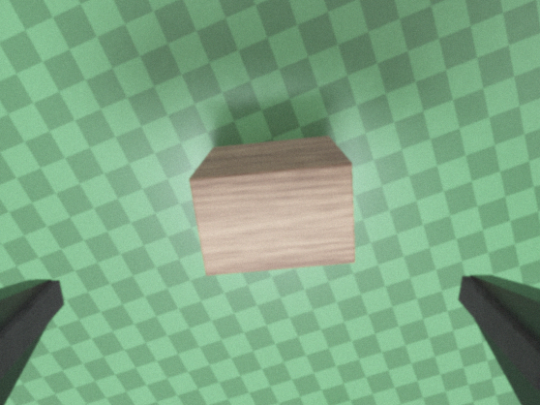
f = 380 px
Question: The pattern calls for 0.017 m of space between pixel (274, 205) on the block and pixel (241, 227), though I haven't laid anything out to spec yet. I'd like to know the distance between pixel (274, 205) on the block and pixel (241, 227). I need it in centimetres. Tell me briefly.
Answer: Going straight from pixel (274, 205) on the block to pixel (241, 227) covers 1.5 centimetres.

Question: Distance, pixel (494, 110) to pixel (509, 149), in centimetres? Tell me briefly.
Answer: Pixel (494, 110) and pixel (509, 149) are 2.3 centimetres apart.

